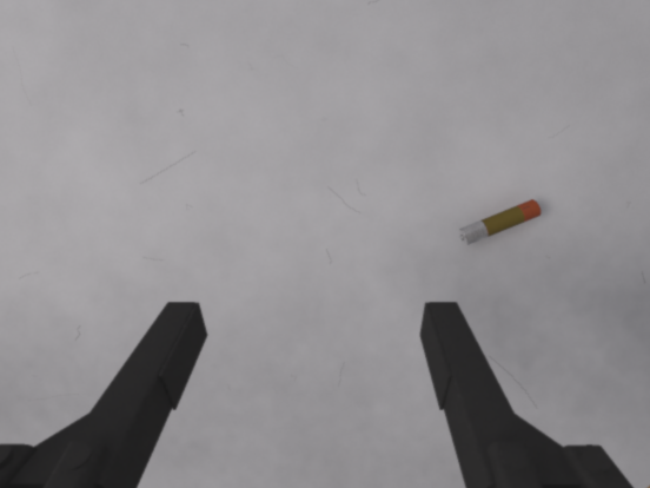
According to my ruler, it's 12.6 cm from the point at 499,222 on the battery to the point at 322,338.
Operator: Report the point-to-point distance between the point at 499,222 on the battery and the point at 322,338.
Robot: Straight line: 12.6 cm.
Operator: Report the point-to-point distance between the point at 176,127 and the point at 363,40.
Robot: It comes to 11.7 cm.
